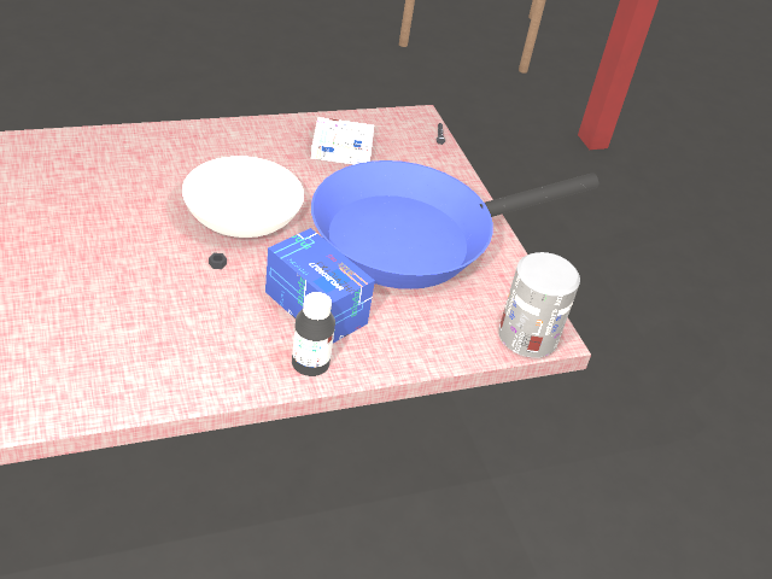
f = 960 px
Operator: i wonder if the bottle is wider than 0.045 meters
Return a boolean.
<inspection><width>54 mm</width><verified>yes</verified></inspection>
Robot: True.
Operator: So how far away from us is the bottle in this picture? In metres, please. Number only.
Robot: 1.335
